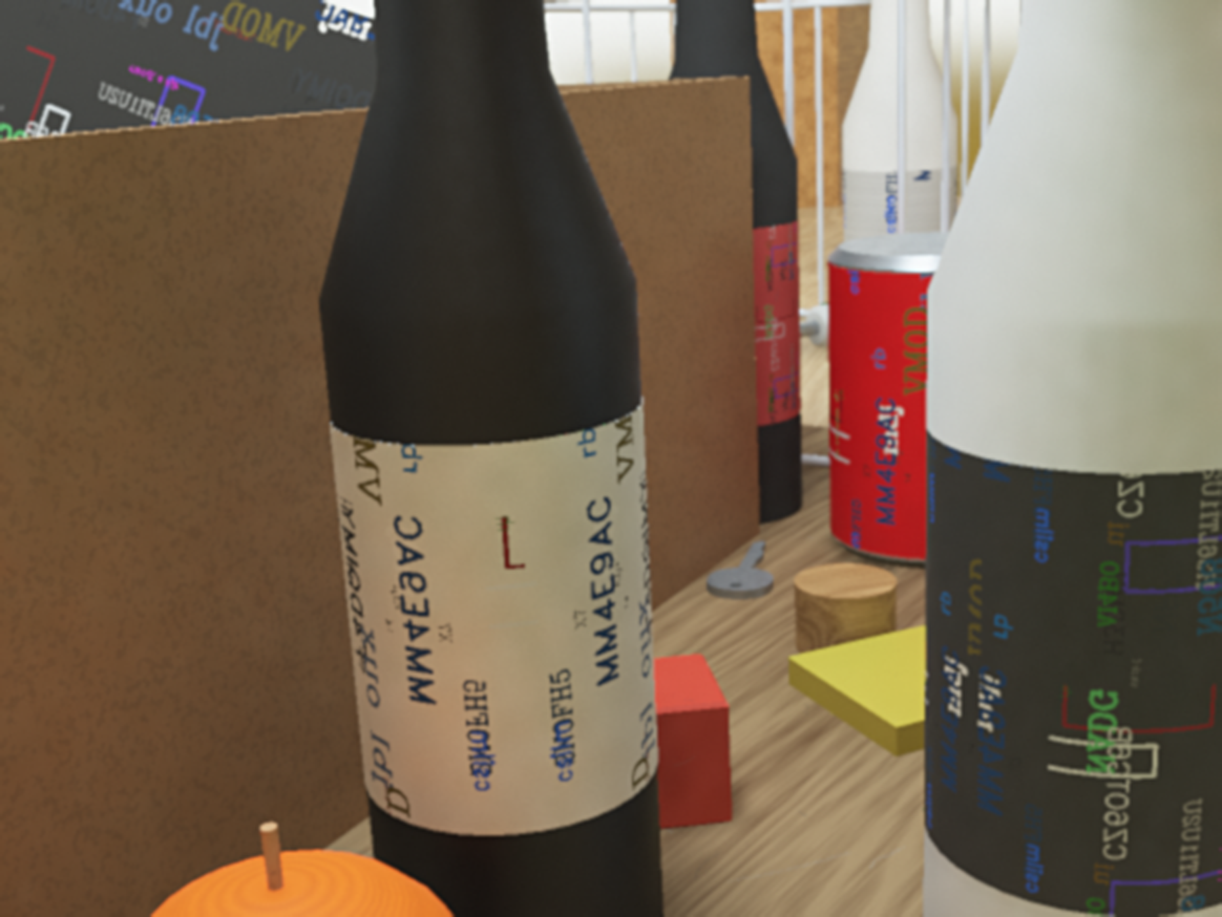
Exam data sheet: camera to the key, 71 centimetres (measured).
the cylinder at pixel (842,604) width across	4 centimetres
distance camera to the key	71 centimetres
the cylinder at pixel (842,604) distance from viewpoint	61 centimetres
